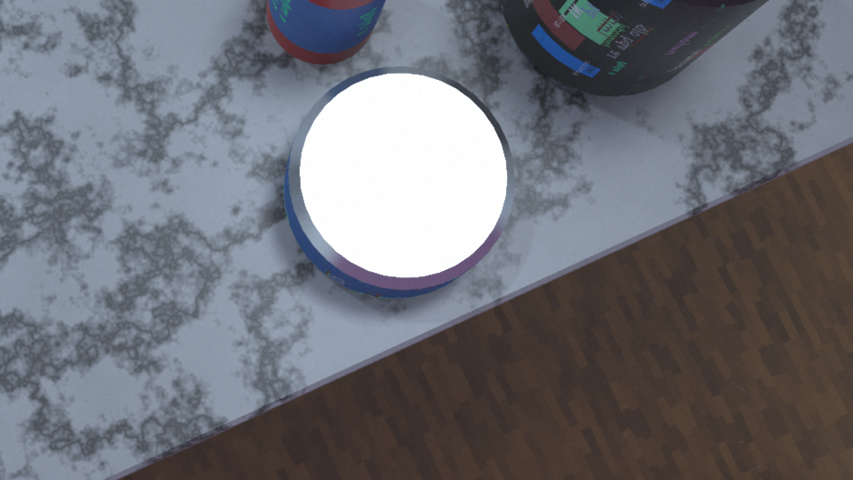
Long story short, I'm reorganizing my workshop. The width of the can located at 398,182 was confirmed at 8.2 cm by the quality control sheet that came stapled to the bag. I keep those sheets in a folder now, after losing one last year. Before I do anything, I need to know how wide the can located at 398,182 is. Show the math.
True span ~ 8.2 cm (as stated)
Answer: 8.2 cm
